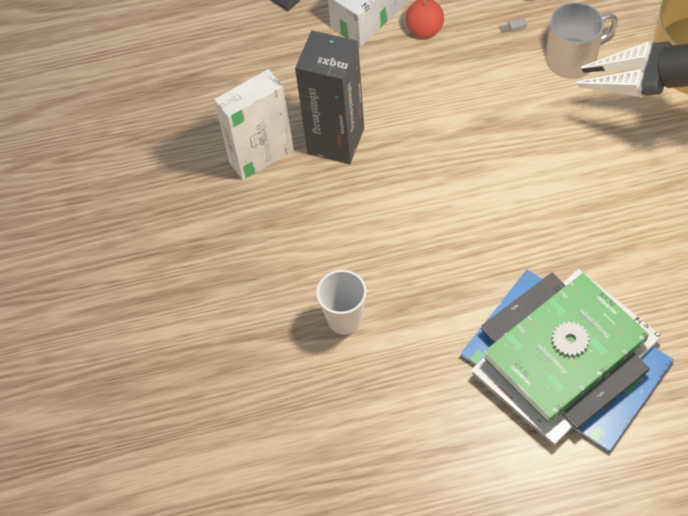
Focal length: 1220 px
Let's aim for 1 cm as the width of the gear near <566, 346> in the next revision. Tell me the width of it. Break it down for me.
Depth ≈ 166.9 cm
Edges: (551, 337), (588, 342)
Apparent size = √((588 − 551)² + (342 − 337)²) = 37 px
Real size = depth × apparent size ÷ focal length = 166.9 × 37 ÷ 1220 = 5.1 cm
